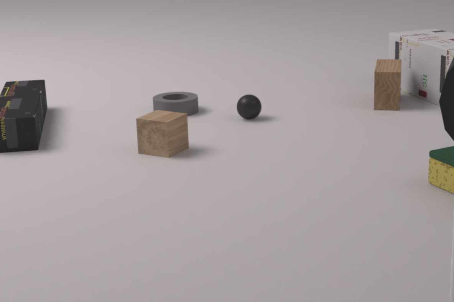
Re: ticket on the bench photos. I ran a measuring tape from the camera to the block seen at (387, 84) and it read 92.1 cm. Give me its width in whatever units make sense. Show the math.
Depth = 92.1 cm, as given
Opposite edges: (374, 84), (400, 85)
Span in pixels = sqrt((400 - 374)^2 + (85 - 84)^2) = 26 px
Focal length: about 860 px
Physical span = depth * span in pixels / focal length = 92.1 * 26 / 860 = 2.8 cm
